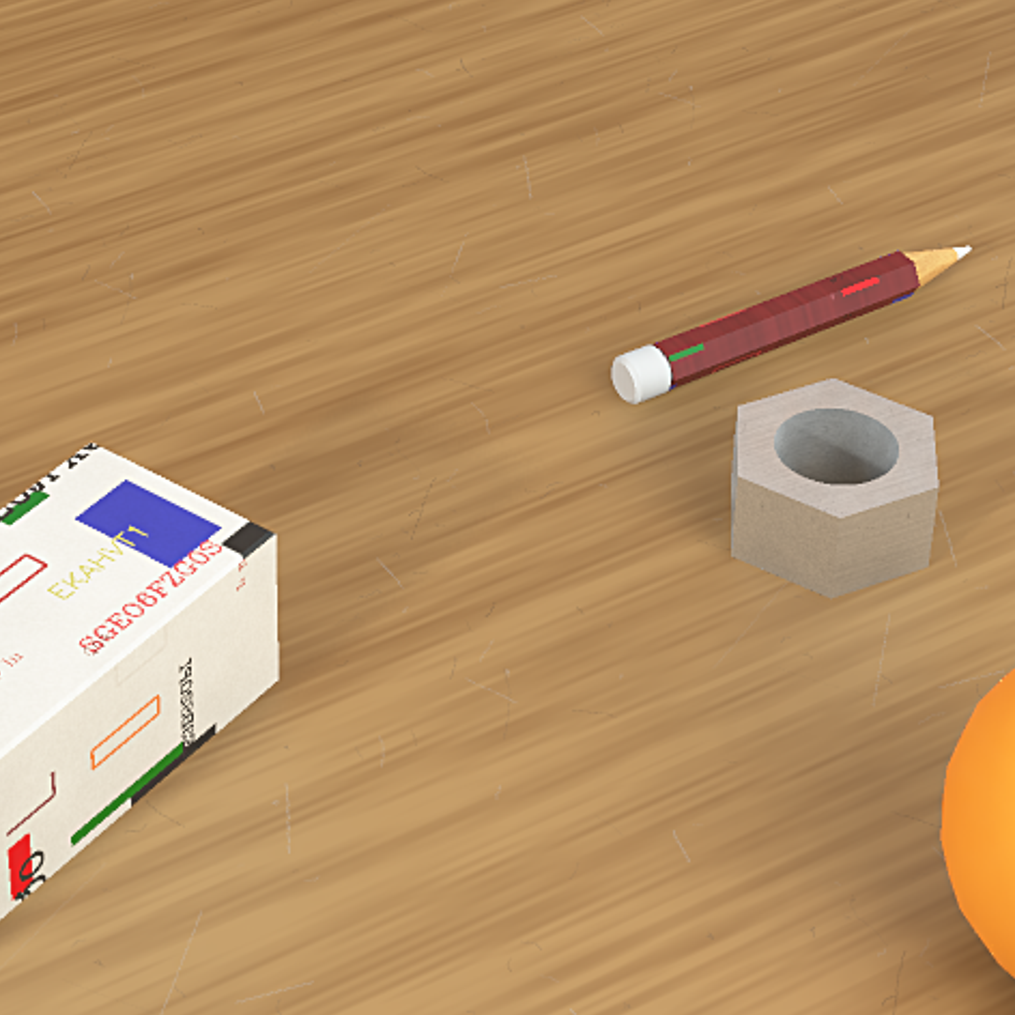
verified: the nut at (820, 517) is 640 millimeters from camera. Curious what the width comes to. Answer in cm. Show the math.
Depth = 64.0 cm (from the question)
Opposite edges: (732, 488), (938, 488)
Span in pixels = 938 - 732 = 206 px
Focal length ≈ 3310 px
Real span = depth · span in pixels / focal length = 64.0 · 206 / 3310 = 4.0 cm
